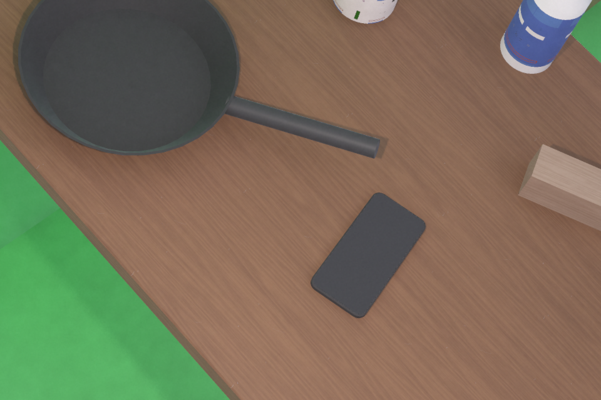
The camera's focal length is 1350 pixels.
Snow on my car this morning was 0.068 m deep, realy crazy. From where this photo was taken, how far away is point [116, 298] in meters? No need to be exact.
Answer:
2.4 m from the camera.
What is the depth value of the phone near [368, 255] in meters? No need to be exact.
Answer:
Estimated at 1.5 m.
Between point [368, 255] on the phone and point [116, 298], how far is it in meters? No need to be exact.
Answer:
Roughly 1 m.
